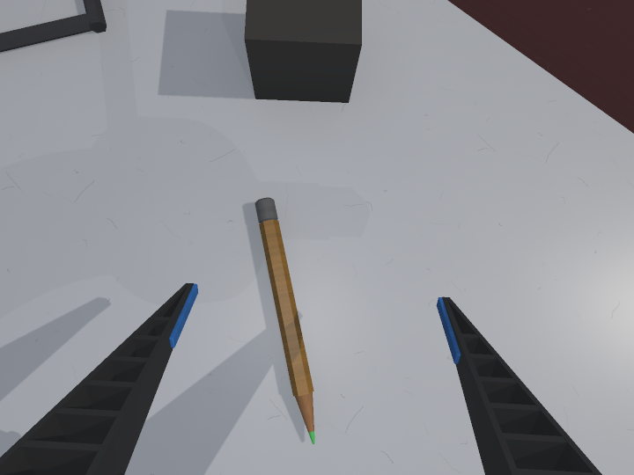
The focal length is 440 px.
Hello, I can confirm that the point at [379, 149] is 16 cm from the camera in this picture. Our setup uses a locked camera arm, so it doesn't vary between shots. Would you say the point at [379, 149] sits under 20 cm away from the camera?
Yes.
